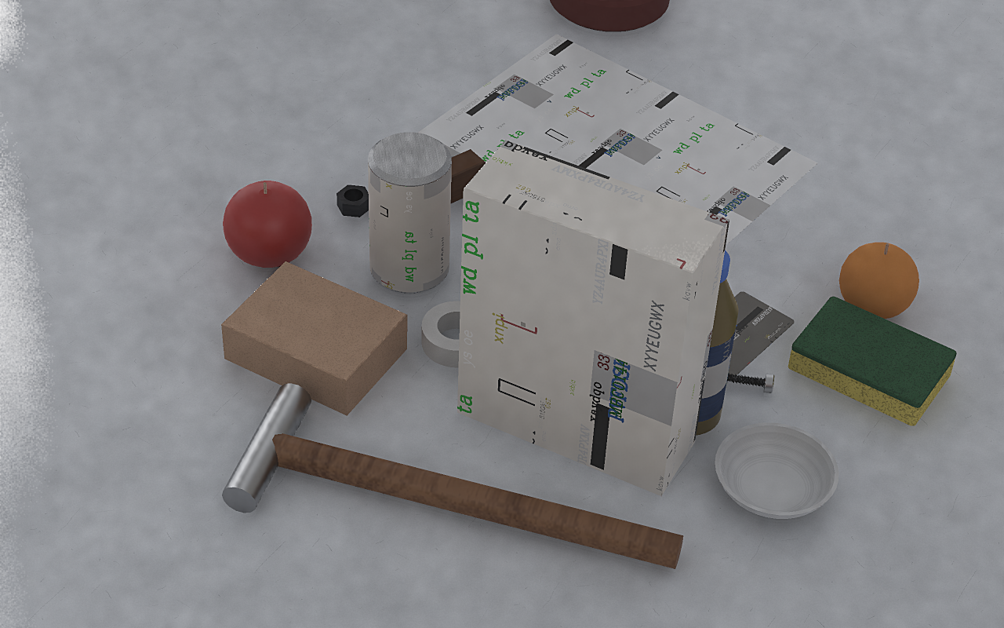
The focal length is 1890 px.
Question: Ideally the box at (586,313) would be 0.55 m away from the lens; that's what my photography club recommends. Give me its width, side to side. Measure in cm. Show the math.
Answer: Distance ≈ 135.8 cm
Endpoints: (461, 274), (707, 362)
Span in the image = √((707 - 461)² + (362 - 274)²) = 261 px
Actual span = distance · span in the image / focal length = 135.8 · 261 / 1890 = 18.8 cm
